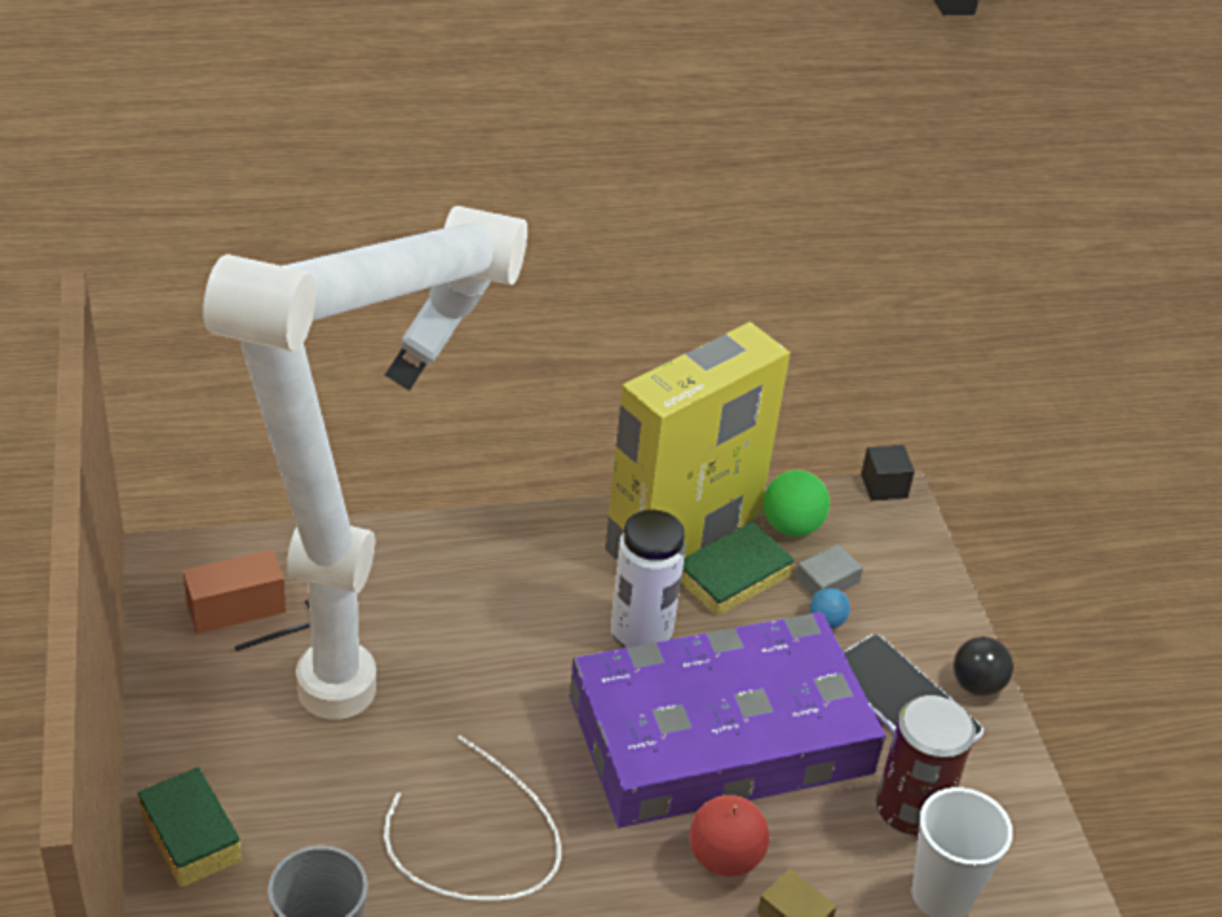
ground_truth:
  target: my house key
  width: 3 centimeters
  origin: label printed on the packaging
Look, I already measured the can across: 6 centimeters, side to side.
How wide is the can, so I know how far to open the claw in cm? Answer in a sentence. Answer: That's given as 6 centimeters.
